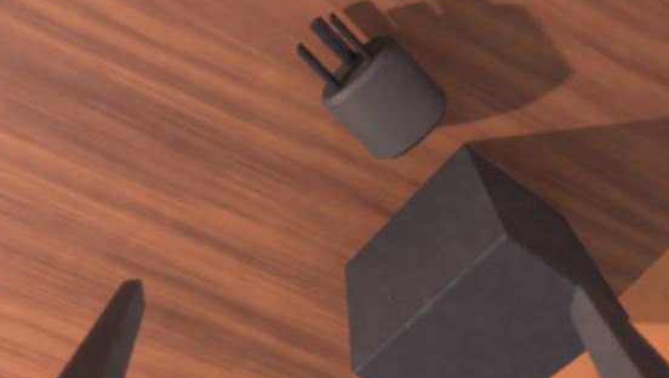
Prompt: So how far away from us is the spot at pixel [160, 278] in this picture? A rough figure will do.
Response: 0.24 m.

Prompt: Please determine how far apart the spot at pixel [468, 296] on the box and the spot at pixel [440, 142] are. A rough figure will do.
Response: 0.06 m.

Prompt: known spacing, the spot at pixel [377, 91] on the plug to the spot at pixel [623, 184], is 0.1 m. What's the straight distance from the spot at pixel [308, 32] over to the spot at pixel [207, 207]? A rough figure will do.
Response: 0.07 m.

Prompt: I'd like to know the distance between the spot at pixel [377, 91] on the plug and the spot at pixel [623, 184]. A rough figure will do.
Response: 0.1 m.

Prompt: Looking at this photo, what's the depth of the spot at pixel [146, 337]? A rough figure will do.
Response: 0.25 m.

